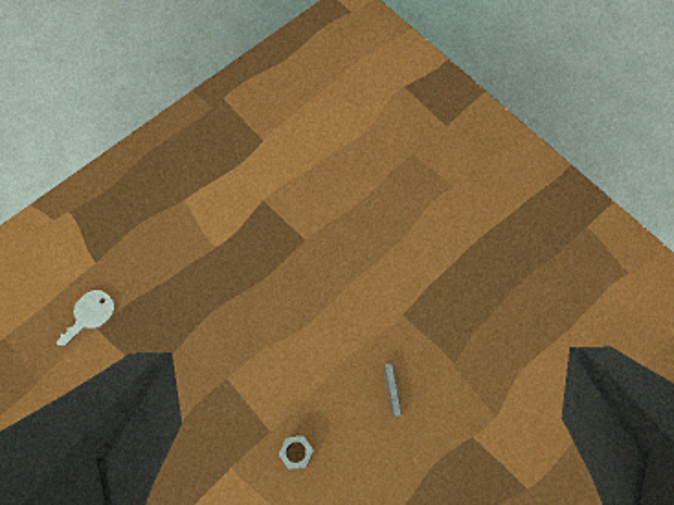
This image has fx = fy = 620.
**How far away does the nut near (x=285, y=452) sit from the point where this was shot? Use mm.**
roughly 388 mm

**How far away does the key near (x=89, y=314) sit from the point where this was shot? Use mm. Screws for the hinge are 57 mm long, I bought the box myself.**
roughly 435 mm

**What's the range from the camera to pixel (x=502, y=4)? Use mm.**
roughly 1434 mm

